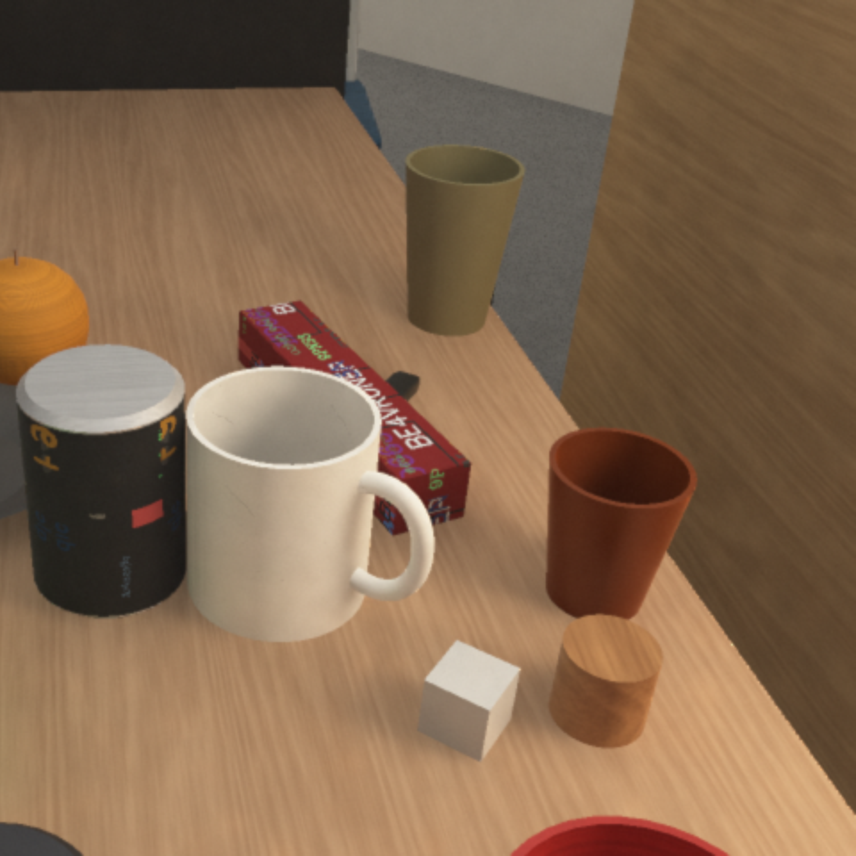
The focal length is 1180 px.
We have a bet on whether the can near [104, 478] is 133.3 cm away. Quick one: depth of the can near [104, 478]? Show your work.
Real size ≈ 12.6 cm
Edge pixels: (100, 345), (103, 617)
Apparent size = √((103 − 100)² + (617 − 345)²) = 272 px
Depth = focal length × real size ÷ apparent size = 1180 × 12.6 ÷ 272 = 54.7 cm
